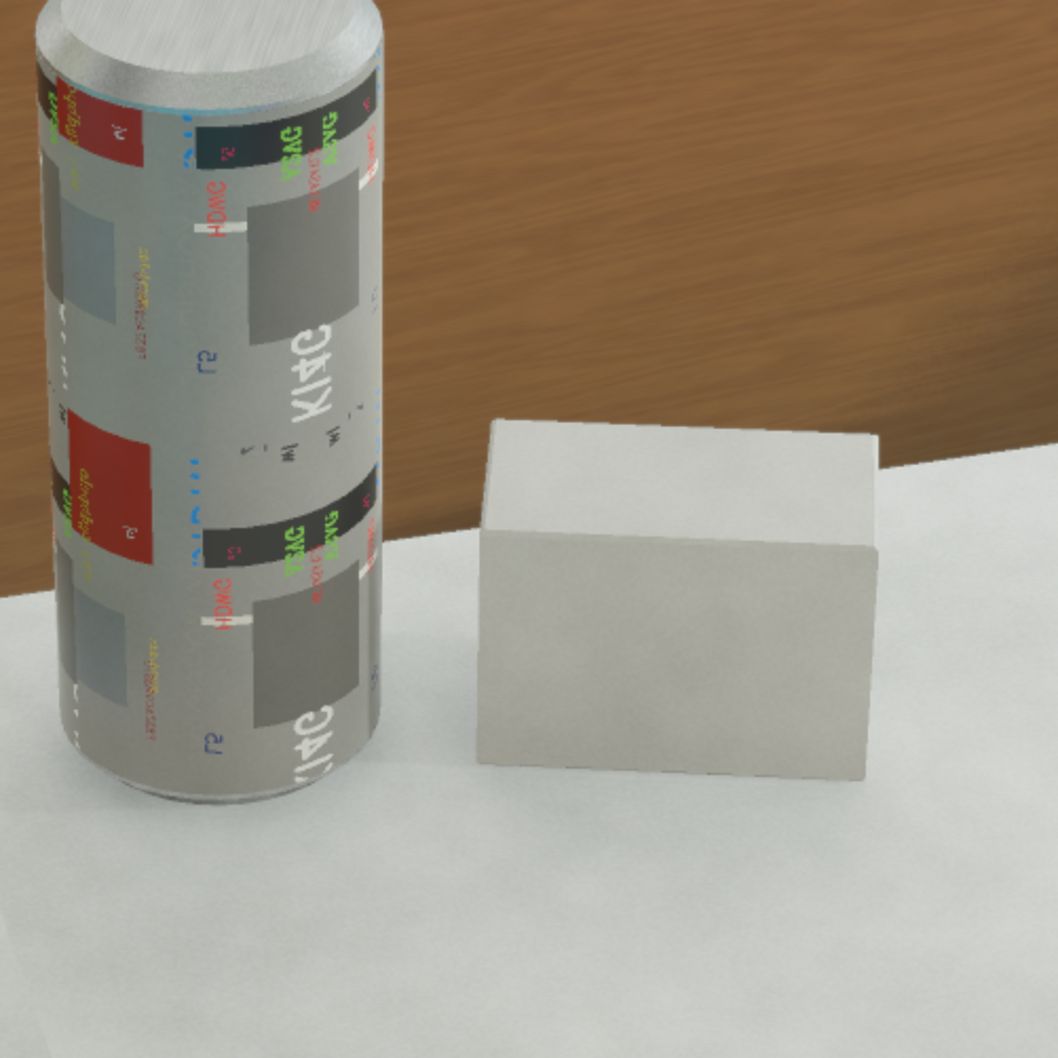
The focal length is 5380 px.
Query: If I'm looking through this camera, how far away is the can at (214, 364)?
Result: 82.3 cm
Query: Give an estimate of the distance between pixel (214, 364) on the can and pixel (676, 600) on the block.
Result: 9 cm
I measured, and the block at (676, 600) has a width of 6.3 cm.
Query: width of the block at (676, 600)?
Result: 6.3 cm
